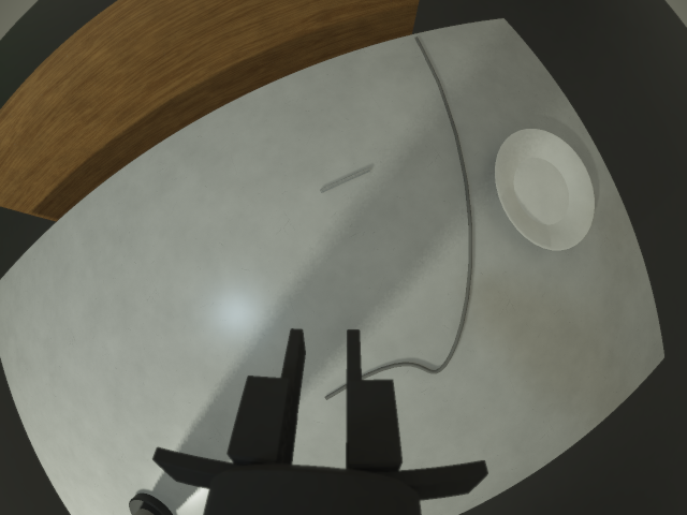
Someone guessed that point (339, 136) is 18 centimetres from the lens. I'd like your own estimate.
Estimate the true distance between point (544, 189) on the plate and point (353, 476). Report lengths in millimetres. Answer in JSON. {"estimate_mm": 446}
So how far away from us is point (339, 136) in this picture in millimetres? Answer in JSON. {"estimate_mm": 393}
